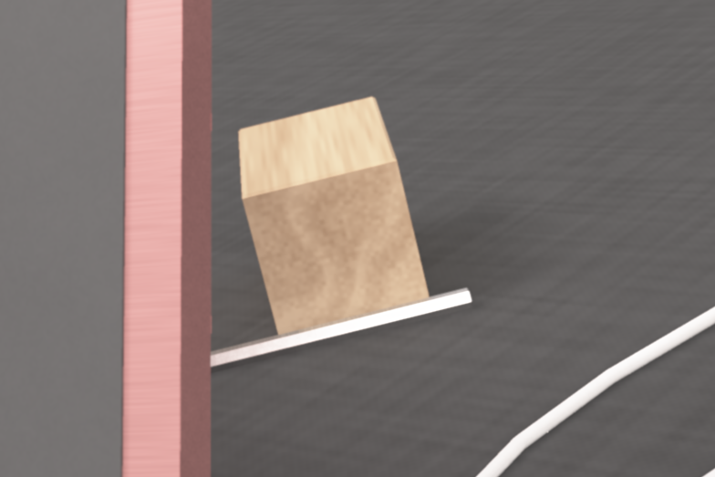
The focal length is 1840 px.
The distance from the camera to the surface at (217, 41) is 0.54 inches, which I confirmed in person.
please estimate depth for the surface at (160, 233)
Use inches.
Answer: About 10 inches from the camera.
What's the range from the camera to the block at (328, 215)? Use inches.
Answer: Around 18 inches.
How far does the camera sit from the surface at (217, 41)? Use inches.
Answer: 0.54 inches can't be right. It looks like about 33 inches.
